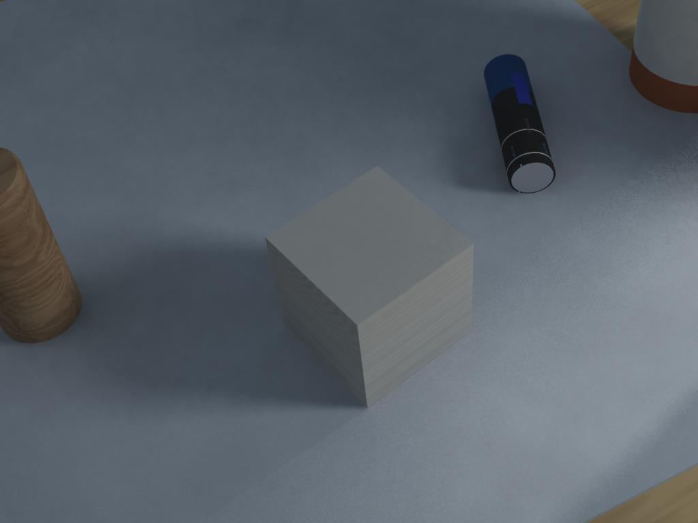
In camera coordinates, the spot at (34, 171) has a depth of 17 inches.
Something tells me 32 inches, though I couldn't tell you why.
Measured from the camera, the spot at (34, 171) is 17 inches away.
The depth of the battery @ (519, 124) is 16 inches.
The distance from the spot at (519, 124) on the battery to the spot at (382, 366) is 5 inches.
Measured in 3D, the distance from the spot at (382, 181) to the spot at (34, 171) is 7 inches.
